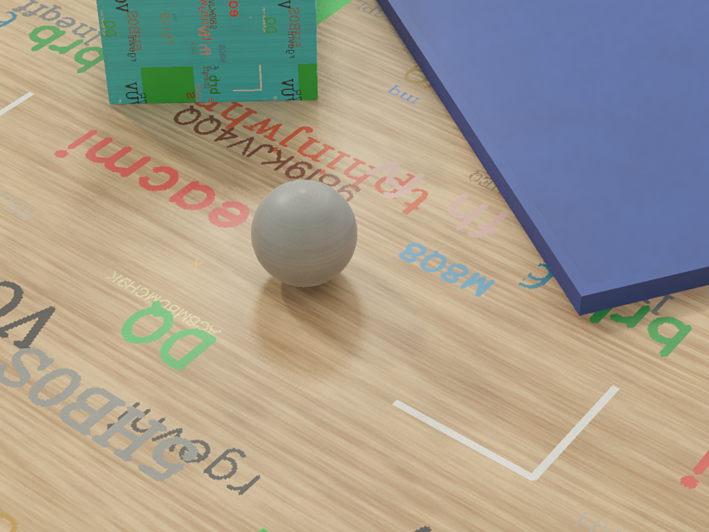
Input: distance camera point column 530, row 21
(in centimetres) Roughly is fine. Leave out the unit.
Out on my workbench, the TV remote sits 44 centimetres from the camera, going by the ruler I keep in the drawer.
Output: 80
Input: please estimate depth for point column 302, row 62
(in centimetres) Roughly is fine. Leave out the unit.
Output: 74
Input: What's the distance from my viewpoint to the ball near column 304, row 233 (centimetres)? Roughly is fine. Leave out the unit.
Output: 63
